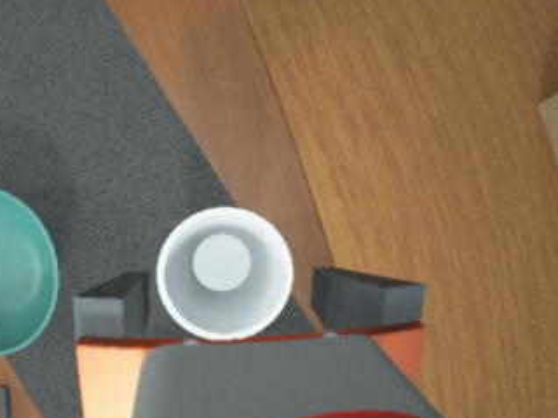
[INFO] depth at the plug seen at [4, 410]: 273 millimetres.
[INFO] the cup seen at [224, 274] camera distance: 310 millimetres.
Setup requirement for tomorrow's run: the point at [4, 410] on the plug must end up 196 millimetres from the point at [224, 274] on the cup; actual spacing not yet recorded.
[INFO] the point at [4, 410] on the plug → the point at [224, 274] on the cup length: 207 millimetres.
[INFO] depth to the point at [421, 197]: 1330 millimetres.
